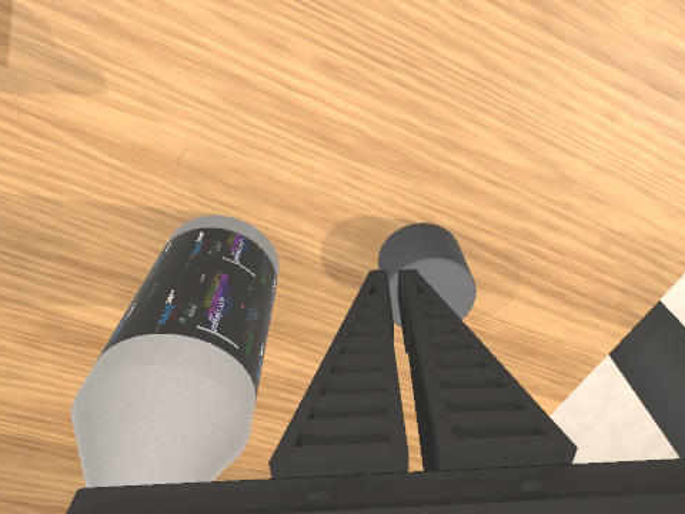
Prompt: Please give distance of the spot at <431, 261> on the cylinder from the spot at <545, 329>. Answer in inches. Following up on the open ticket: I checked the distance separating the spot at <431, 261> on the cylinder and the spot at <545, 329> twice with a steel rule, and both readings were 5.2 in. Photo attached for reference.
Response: It comes to 5.2 in.

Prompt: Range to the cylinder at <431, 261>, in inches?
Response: That's 9.6 in.

